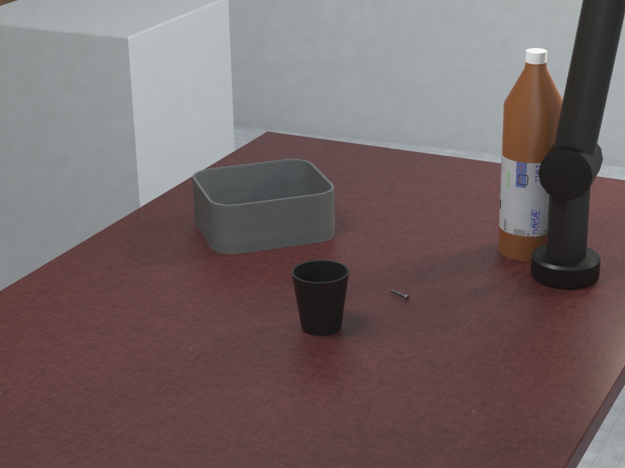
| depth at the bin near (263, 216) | 2.1 m |
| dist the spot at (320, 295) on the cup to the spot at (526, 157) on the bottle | 0.4 m |
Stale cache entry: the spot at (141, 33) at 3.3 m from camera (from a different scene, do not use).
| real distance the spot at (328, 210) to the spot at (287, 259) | 0.1 m |
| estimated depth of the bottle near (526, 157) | 2 m |
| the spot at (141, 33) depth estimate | 3.1 m |
